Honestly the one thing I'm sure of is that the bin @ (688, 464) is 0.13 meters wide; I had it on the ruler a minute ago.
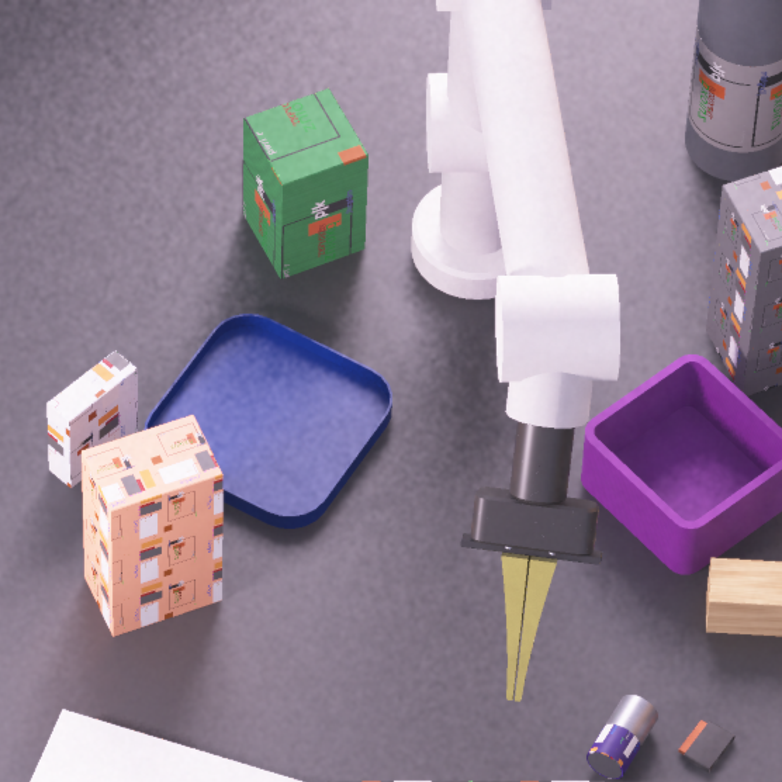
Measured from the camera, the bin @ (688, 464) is 4.33 meters away.
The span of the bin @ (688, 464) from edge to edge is 0.13 meters.
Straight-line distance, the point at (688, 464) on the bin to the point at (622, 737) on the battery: 0.25 meters.
